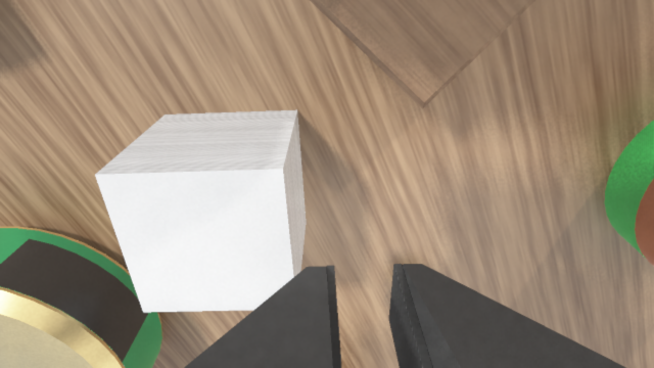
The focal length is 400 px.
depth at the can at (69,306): 11.8 centimeters
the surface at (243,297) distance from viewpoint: 10 centimeters
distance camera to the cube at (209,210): 8.7 centimeters
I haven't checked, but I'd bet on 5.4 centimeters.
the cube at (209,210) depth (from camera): 8.7 centimeters
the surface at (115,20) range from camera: 10.6 centimeters
